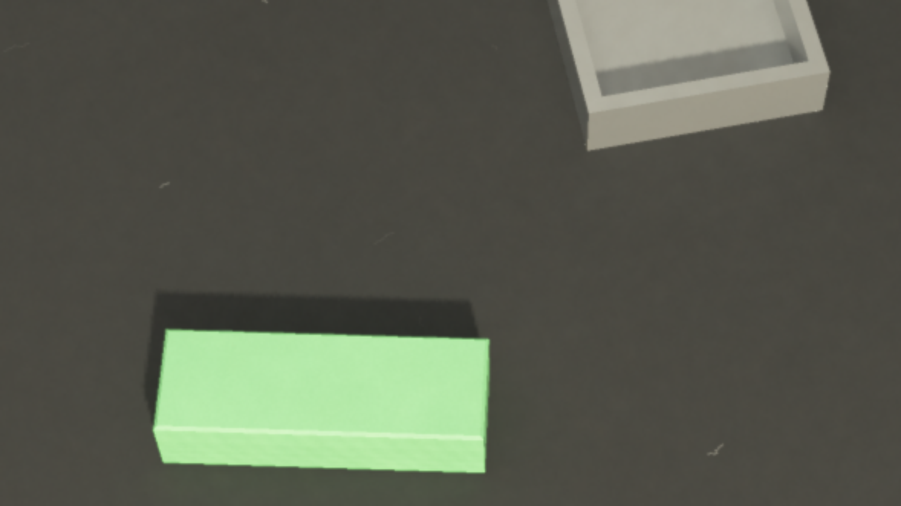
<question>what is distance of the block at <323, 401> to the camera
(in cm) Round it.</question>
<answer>Roughly 55 centimeters</answer>
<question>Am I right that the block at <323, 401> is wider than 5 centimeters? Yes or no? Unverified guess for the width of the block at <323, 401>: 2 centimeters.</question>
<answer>No</answer>
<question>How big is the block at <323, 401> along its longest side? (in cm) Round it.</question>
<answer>Roughly 8 centimeters</answer>
